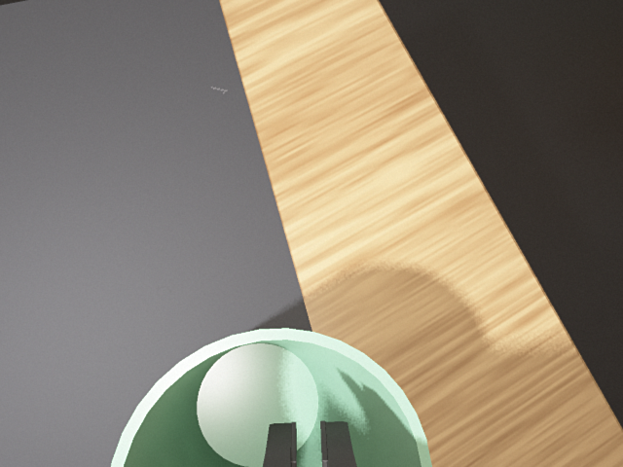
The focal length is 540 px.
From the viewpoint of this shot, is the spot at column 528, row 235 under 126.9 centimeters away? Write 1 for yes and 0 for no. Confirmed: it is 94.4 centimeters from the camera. 1
